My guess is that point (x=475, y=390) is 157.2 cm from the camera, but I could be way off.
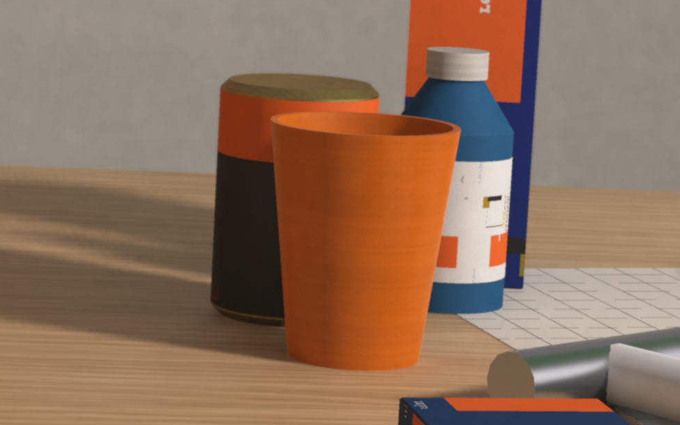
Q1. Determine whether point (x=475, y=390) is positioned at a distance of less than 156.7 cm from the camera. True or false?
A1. true

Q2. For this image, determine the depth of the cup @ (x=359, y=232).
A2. 113.2 cm.

